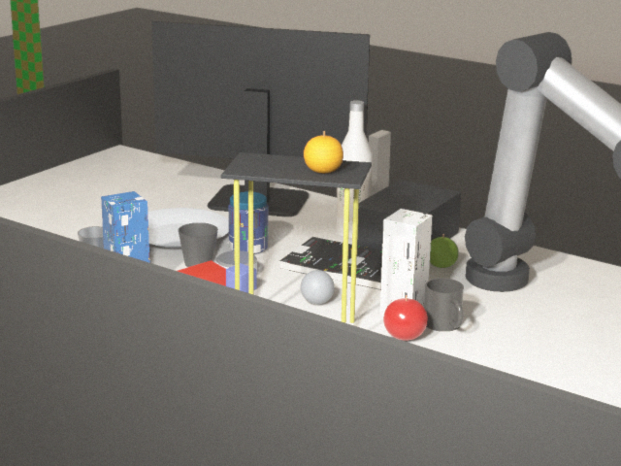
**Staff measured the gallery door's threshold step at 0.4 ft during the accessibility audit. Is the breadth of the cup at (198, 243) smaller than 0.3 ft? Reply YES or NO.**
YES

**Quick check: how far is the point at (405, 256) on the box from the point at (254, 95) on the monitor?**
Somewhere around 2.3 ft.

